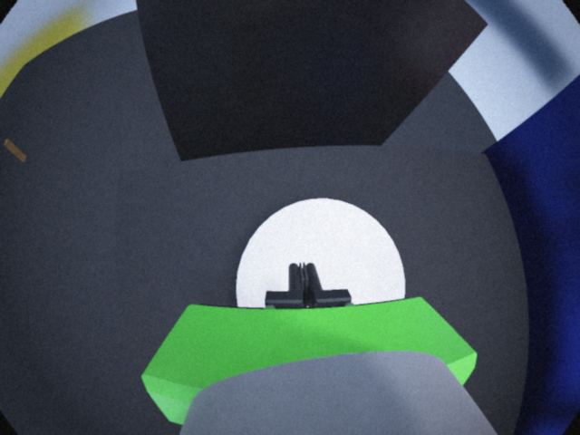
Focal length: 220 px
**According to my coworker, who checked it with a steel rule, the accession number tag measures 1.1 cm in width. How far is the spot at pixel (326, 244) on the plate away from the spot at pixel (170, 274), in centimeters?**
17.9

